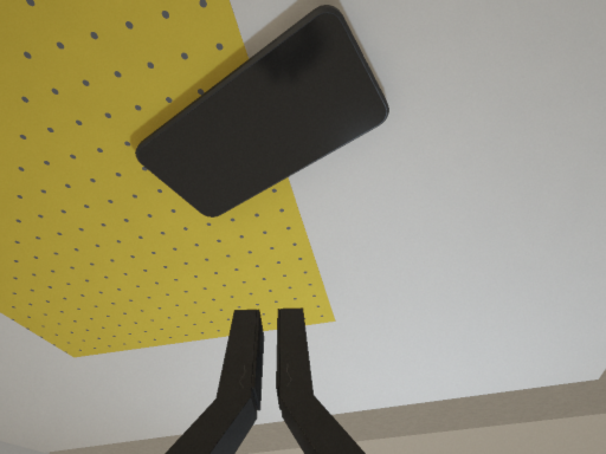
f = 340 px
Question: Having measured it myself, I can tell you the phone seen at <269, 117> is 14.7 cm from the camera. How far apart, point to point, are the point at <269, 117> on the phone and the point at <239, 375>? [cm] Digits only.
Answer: 10.7

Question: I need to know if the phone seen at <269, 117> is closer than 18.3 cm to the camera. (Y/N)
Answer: Y

